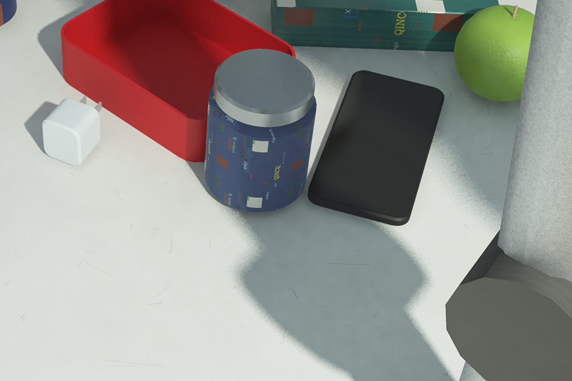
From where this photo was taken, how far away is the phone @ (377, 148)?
about 34.6 inches
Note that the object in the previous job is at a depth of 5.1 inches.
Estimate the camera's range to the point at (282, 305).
about 30.5 inches
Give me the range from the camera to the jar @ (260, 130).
about 30.5 inches
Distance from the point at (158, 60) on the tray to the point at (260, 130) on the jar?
about 7.6 inches
